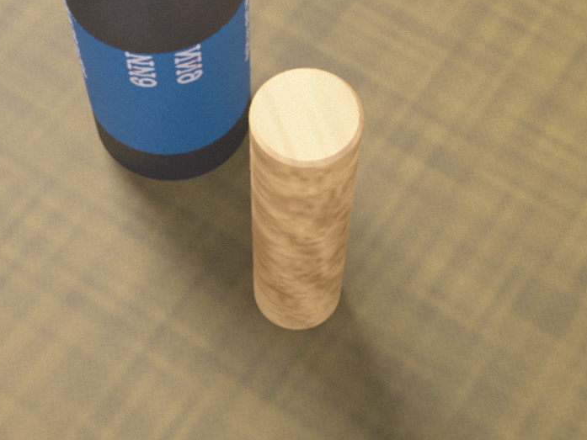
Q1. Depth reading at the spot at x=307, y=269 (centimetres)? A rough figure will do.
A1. 28

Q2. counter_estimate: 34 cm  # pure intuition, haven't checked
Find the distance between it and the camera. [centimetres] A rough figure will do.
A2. 28

